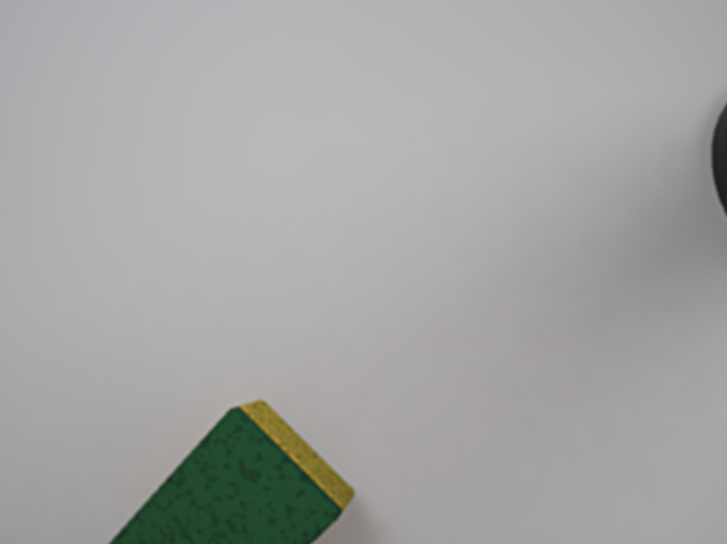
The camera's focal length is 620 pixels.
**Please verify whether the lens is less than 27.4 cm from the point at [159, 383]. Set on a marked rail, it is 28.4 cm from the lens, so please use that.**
nope

